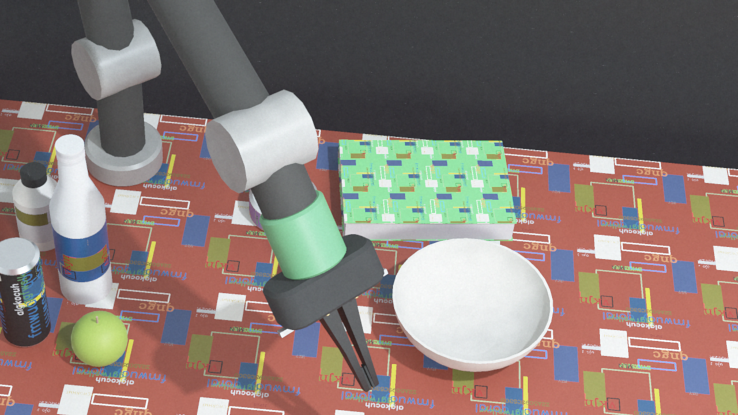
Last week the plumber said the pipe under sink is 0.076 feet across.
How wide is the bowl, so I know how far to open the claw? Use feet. It measures about 0.6 feet.
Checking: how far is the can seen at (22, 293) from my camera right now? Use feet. Around 5 feet.
